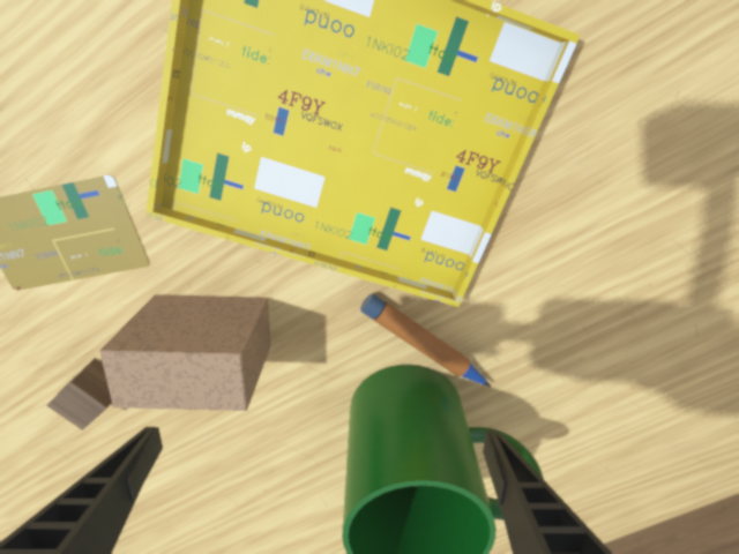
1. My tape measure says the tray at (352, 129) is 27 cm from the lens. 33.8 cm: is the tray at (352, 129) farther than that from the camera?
No.
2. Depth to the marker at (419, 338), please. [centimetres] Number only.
31.5
